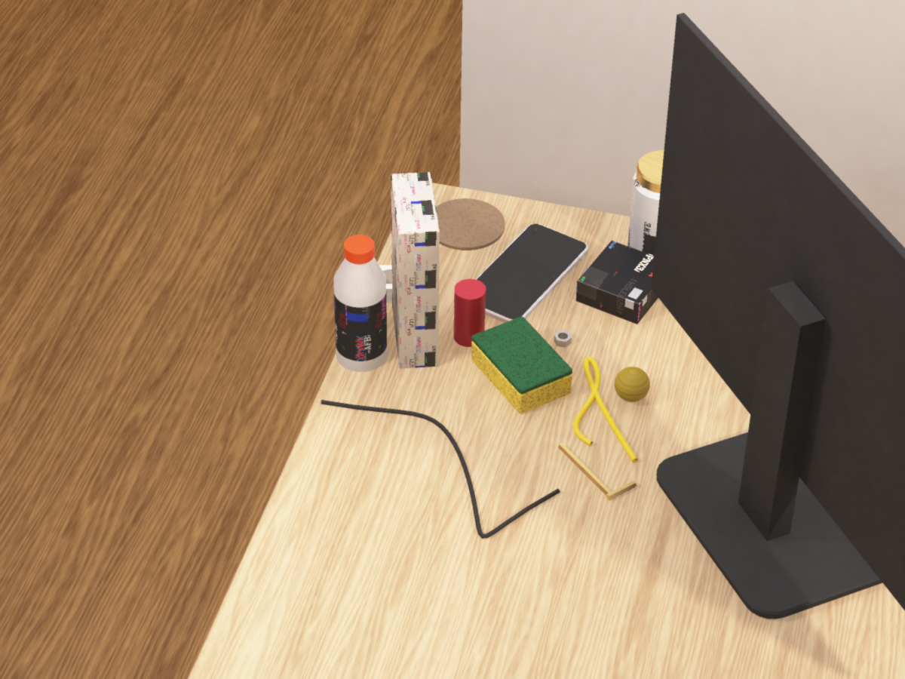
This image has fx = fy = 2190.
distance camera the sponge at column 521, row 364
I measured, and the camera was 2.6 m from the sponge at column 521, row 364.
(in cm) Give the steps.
Depth = 260.0 cm (from the question)
There's nothing to calculate: the depth is 260.0 cm.
